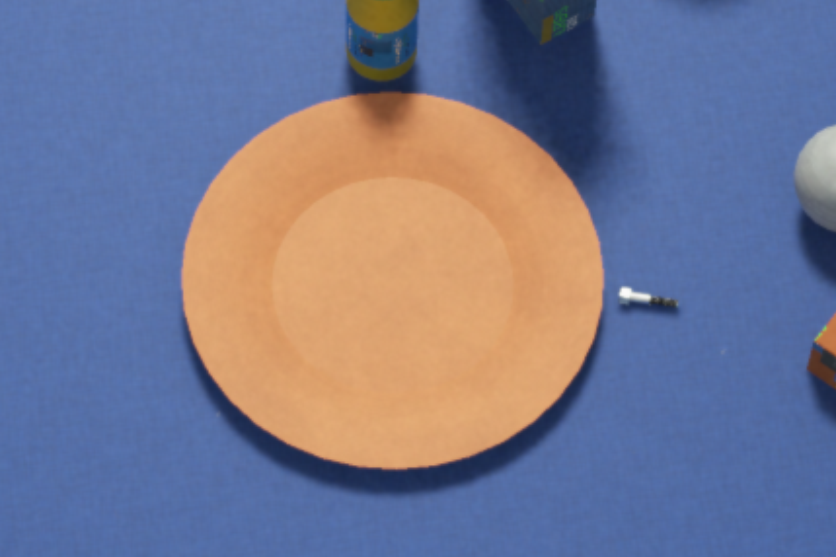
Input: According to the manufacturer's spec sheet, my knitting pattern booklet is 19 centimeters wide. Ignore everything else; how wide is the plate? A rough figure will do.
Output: Around 25 centimeters
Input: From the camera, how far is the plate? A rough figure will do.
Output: Around 226 centimeters
